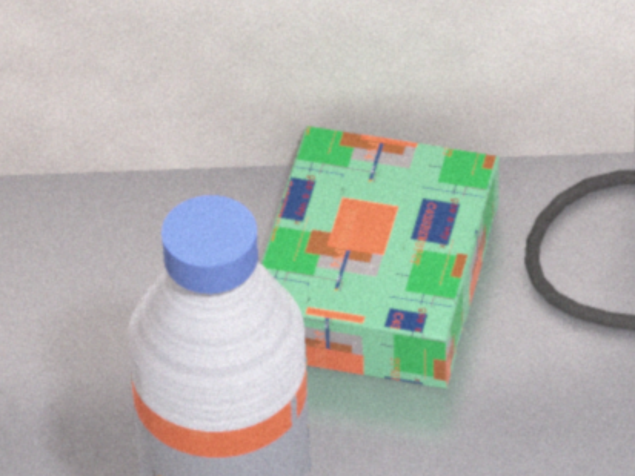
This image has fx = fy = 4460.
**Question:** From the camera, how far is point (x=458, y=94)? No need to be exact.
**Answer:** Around 5 ft

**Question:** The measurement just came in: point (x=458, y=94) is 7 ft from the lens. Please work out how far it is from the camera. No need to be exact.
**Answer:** 7 ft

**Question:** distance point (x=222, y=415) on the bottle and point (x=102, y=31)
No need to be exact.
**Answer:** Around 1 ft

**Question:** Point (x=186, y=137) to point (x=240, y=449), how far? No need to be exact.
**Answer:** Around 1 ft

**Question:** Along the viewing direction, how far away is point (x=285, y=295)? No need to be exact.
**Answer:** Around 6 ft

